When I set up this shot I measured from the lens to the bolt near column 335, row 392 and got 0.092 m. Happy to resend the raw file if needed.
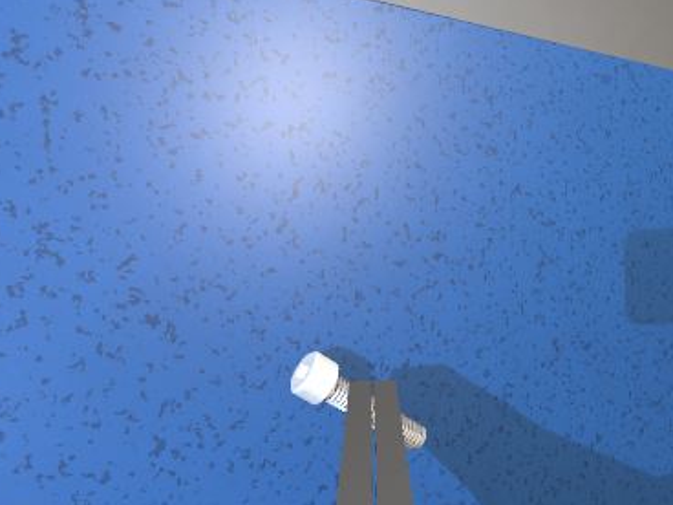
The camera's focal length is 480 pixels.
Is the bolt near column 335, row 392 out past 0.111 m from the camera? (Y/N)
N
